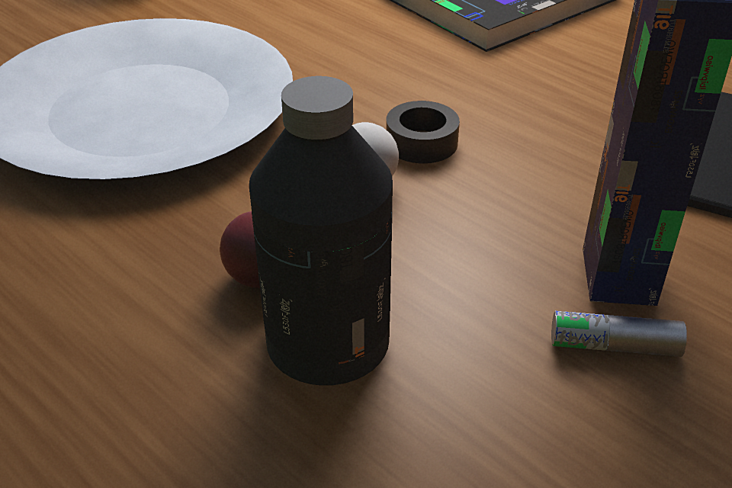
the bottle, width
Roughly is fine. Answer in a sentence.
The bottle has a width of 0.06 meters.

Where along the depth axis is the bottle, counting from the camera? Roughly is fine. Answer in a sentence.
The z-distance from the camera to the bottle is 0.37 meters.

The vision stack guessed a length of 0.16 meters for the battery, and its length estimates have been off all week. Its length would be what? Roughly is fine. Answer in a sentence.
The span of the battery along its longest direction is 0.07 meters.

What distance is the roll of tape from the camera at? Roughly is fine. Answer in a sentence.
The roll of tape sits 0.6 meters from the camera.

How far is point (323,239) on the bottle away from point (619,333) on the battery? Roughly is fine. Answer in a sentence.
As the crow flies, point (323,239) on the bottle to point (619,333) on the battery is 0.17 meters.

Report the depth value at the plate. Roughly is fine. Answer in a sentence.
Measured from the camera, the plate is 0.64 meters away.

